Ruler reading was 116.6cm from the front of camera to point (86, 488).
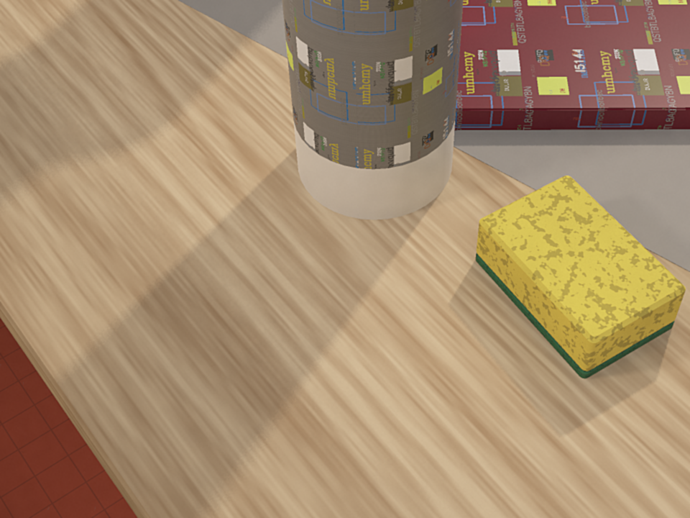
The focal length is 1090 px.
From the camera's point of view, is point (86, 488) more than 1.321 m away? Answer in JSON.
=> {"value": false}
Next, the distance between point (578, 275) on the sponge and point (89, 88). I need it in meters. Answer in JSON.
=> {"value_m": 0.278}
